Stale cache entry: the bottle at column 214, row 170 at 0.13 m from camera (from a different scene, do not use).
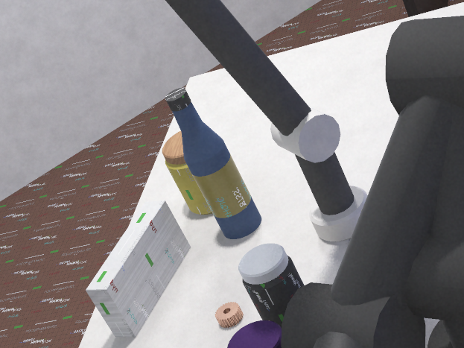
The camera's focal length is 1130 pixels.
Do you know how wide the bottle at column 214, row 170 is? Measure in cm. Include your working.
Distance ~ 155.2 cm
Endpoints: (191, 172), (229, 153)
Apparent size = sqrt((229 - 191)**2 + (172 - 153)**2) = 42 px
True size = distance * apparent size / focal length = 155.2 * 42 / 1130 = 5.8 cm
